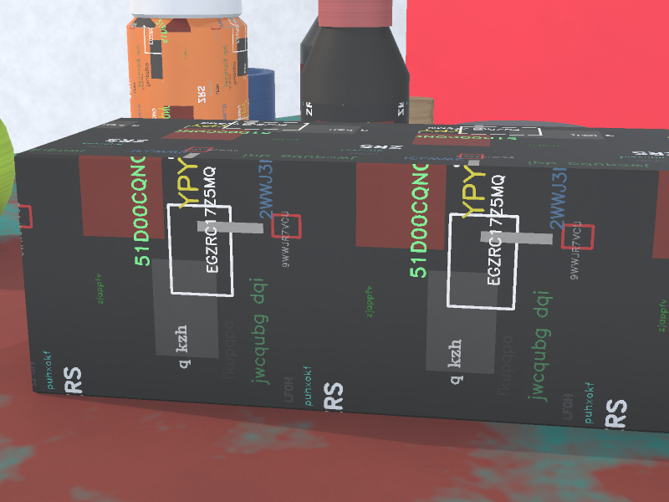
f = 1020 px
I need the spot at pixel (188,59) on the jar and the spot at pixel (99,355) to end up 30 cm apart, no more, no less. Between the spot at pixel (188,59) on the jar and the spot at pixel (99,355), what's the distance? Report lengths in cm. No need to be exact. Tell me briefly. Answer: The distance is about 33 cm.
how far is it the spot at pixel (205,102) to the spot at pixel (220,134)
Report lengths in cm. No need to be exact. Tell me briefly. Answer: That's roughly 30 cm.
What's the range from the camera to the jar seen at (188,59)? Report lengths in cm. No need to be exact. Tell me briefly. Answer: Its depth is about 58 cm.
